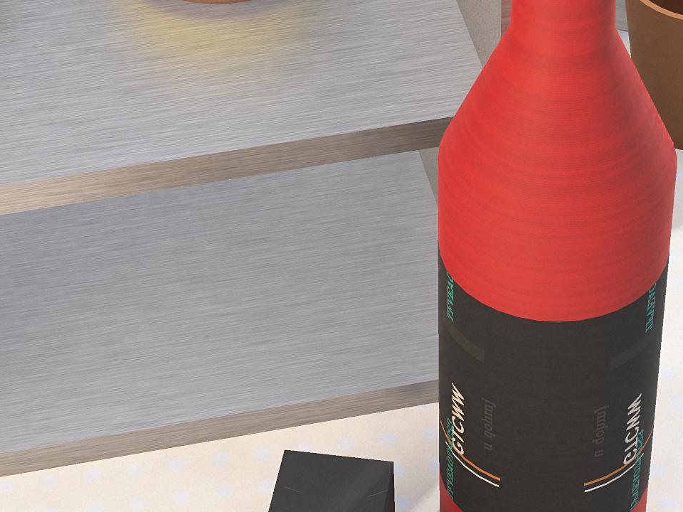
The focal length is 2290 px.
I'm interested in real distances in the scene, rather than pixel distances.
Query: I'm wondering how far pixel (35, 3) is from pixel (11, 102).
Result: 58 mm
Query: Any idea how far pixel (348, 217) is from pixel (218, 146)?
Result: 176 mm
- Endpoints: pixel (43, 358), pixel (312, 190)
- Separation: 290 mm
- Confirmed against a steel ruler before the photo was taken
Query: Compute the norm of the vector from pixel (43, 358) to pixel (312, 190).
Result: 290 mm
